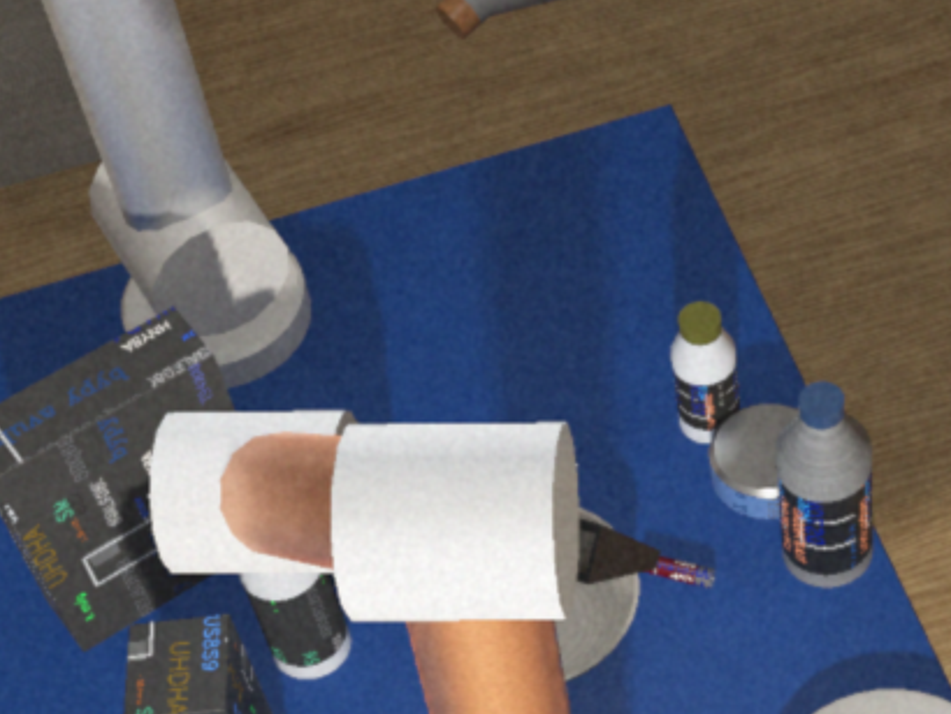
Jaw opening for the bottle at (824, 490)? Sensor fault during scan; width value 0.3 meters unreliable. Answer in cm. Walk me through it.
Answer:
Depth ≈ 155.3 cm
Edges: (778, 484), (870, 484)
Apparent size = 870 - 778 = 92 px
Focal length ≈ 2320 px
True size = depth · apparent size / focal length = 155.3 · 92 / 2320 = 6.2 cm
